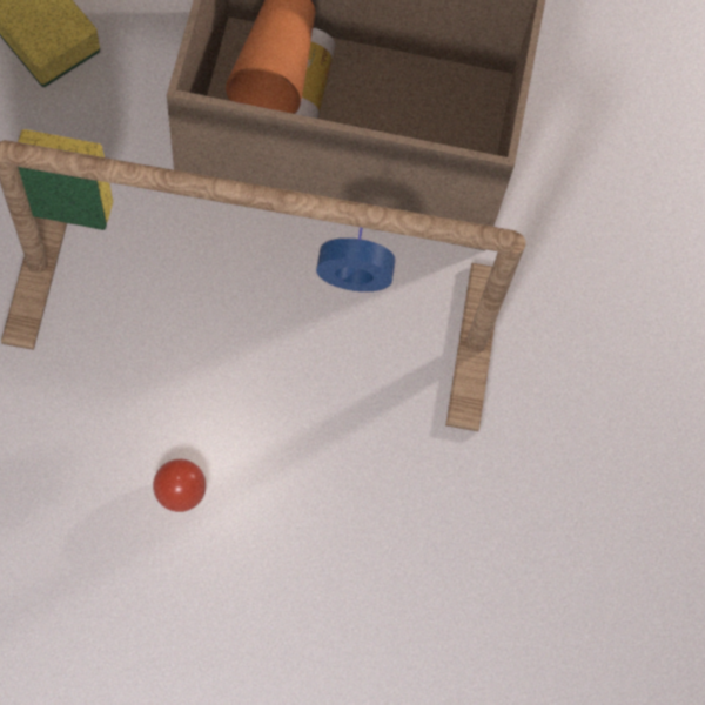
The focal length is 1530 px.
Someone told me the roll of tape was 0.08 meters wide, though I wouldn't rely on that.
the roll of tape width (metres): 0.06
